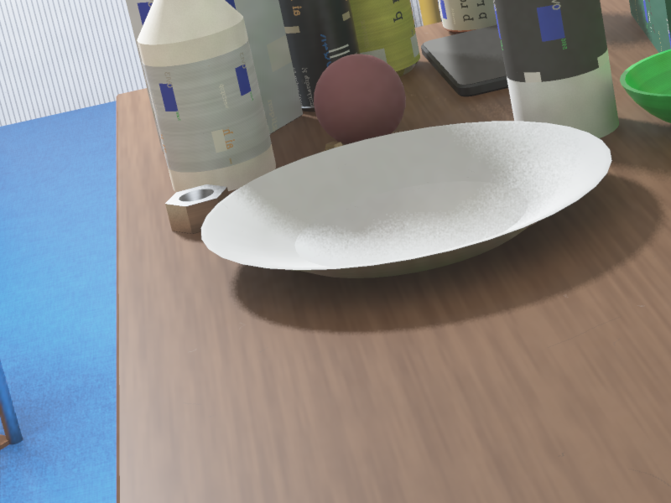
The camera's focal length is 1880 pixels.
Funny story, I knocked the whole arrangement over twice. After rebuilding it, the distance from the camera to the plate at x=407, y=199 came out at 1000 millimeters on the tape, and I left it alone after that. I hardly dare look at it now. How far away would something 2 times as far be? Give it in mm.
2000
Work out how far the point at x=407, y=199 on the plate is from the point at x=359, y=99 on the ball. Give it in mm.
112
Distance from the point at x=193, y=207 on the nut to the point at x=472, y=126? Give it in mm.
161
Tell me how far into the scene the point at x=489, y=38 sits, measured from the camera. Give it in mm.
1281
